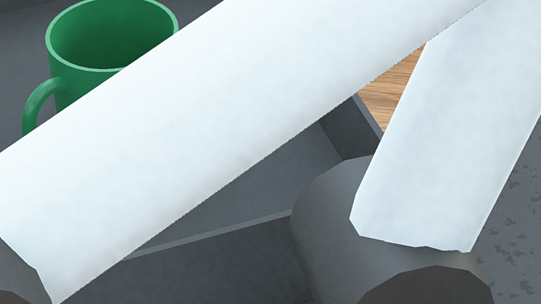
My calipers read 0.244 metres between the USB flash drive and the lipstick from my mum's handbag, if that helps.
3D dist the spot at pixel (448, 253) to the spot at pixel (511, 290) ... 0.194 metres
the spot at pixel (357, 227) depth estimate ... 1.058 metres
